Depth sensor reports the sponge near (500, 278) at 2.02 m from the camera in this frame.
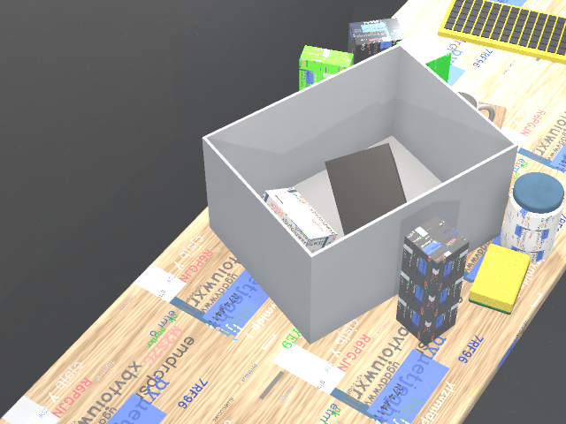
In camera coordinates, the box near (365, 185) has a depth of 2.02 m.
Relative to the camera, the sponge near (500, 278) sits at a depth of 2.02 m.
